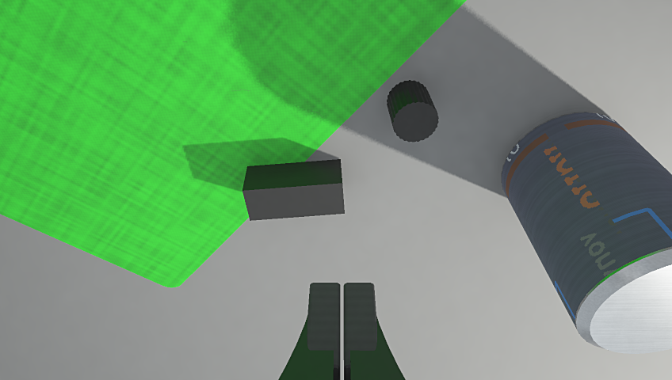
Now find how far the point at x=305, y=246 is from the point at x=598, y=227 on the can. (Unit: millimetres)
182 millimeters

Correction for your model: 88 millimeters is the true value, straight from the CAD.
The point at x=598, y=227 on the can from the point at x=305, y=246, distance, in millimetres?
88 millimeters

